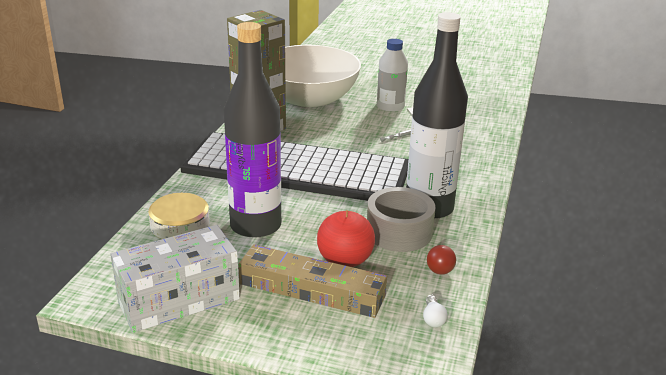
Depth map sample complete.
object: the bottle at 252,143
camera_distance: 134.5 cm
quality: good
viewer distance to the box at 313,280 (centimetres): 126.8
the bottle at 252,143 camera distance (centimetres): 134.5
